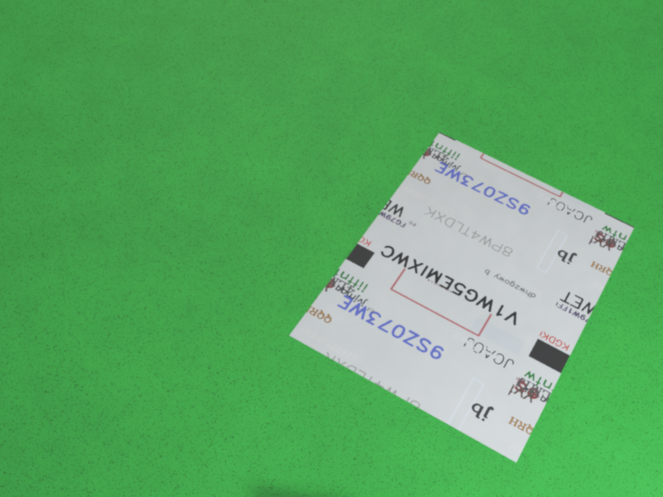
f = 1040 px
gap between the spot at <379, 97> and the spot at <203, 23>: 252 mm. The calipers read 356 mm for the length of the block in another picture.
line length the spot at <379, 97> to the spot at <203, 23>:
252 mm
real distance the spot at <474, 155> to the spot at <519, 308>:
224 mm
